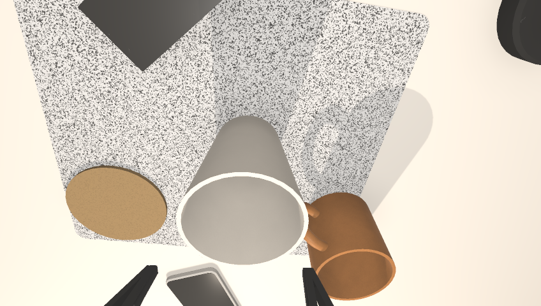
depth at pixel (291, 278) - 15.9 inches
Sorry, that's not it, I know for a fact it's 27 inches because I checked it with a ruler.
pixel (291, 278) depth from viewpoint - 27 inches
